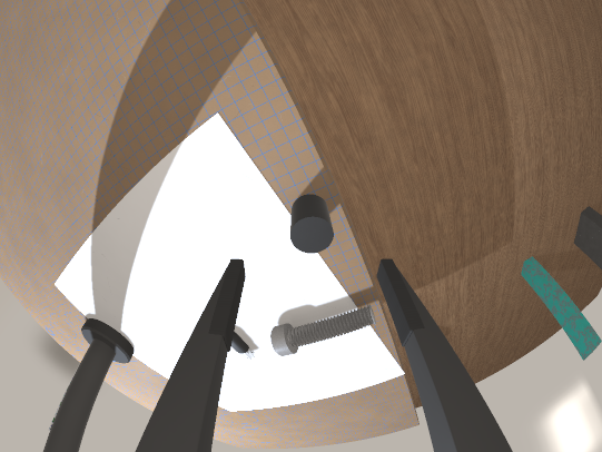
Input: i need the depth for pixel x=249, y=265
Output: 0.195 m
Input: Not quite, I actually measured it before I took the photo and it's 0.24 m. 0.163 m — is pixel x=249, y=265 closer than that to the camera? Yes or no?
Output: no
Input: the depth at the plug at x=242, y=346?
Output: 0.297 m
